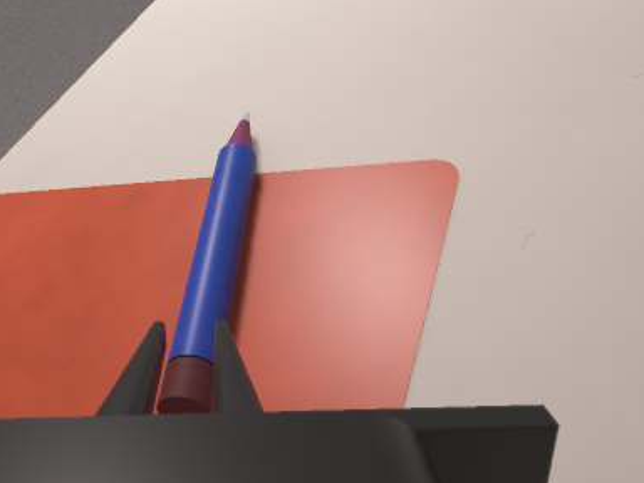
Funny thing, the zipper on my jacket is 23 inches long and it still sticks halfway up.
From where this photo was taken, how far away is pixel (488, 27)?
11.1 inches
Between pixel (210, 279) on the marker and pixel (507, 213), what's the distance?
3.6 inches
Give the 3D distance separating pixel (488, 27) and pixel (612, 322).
6.3 inches
